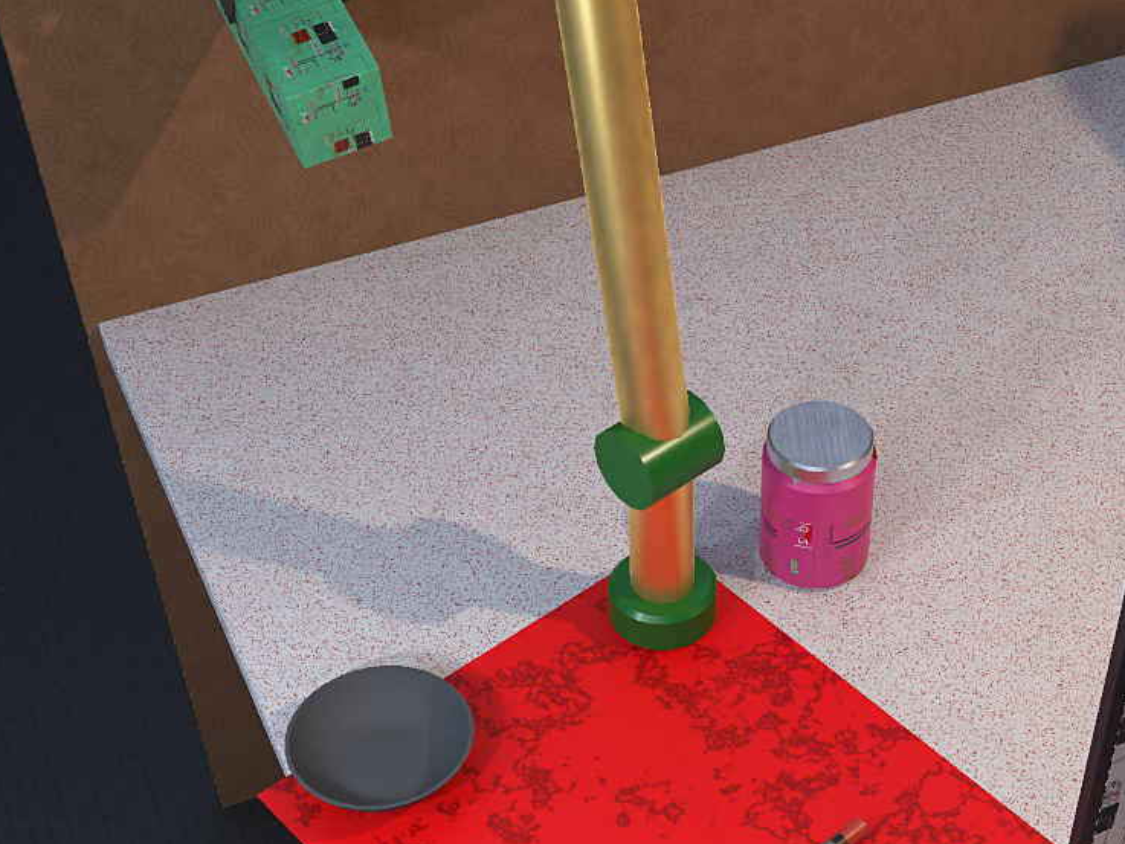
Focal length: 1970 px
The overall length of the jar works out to 14 centimetres.
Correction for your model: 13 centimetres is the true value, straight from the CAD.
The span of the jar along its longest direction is 13 centimetres.
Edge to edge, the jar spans 8 centimetres.
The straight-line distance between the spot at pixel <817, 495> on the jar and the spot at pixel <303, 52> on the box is 44 centimetres.
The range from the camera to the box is 128 centimetres.
